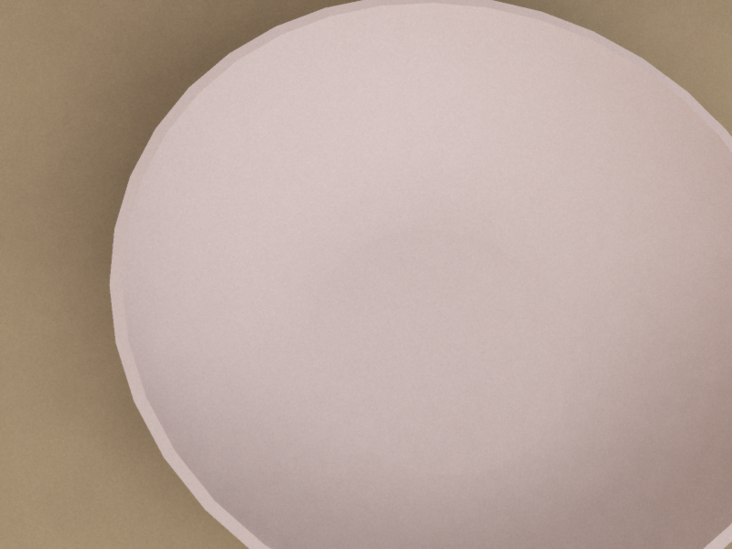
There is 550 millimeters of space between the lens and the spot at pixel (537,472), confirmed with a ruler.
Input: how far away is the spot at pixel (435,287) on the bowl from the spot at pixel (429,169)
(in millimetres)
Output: 50 millimeters
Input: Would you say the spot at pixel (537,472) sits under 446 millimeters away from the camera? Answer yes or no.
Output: no
